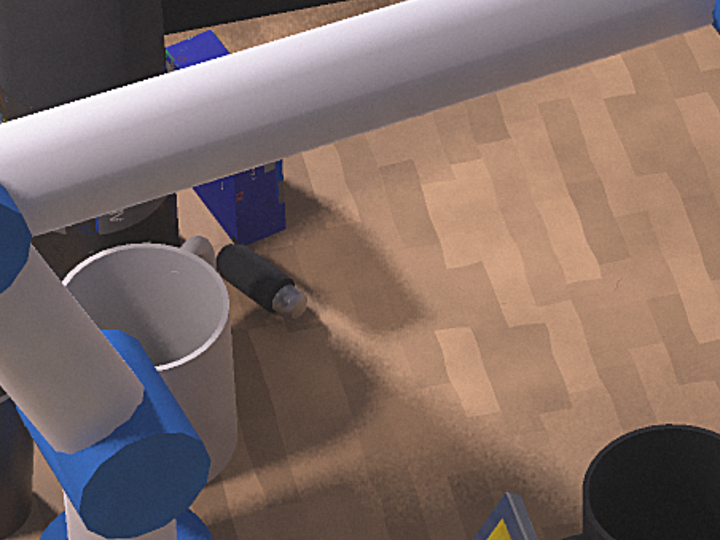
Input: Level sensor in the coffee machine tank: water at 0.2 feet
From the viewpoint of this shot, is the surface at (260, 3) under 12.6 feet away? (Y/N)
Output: Y
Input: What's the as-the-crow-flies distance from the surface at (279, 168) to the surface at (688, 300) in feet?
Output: Just about 0.7 feet.
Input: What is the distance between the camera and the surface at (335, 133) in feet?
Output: Looks like 8 feet.
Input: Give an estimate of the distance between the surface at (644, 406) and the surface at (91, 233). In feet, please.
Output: Around 1 foot.
